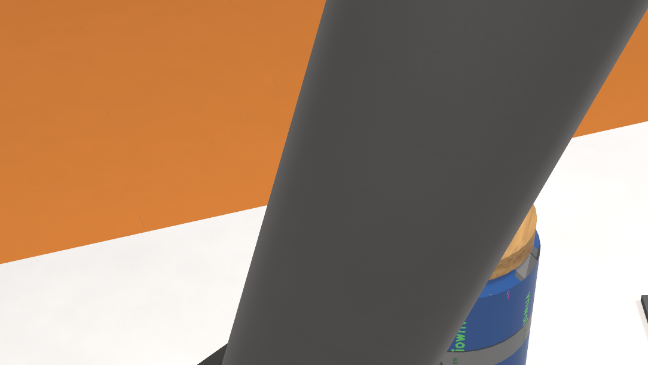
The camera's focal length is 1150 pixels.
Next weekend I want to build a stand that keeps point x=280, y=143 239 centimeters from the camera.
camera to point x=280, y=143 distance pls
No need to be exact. around 190 centimeters
